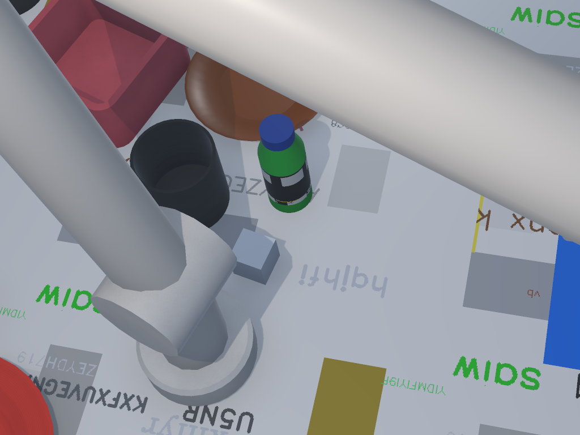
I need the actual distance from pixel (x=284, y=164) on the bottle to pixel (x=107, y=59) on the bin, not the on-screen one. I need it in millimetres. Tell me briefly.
~285 mm
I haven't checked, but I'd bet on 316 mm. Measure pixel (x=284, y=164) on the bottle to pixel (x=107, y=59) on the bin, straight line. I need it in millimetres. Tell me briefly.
Just about 285 mm.
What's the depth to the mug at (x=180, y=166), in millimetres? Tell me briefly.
Looks like 1000 mm.
